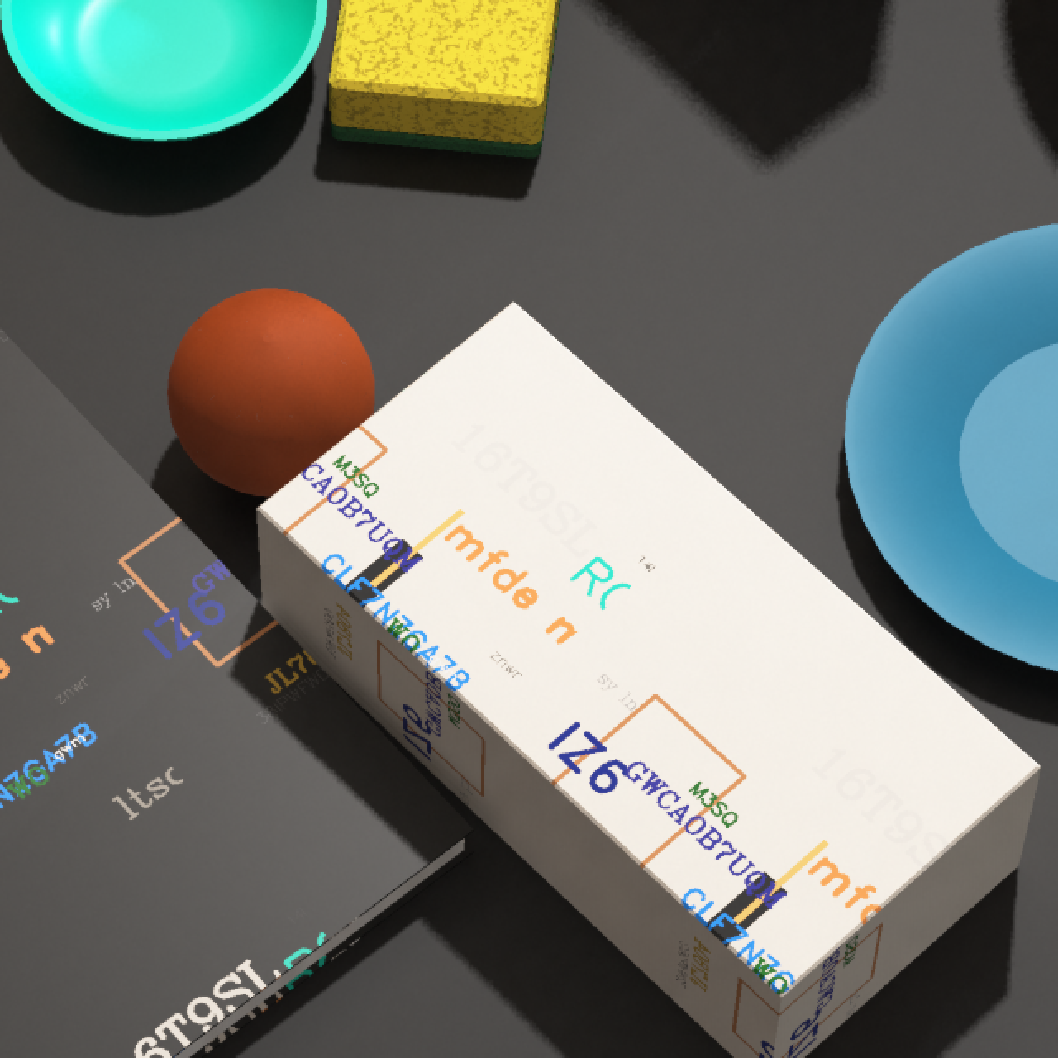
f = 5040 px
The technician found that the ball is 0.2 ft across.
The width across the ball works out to 0.2 ft.
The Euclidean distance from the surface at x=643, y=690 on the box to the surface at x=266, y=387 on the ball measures 0.5 ft.
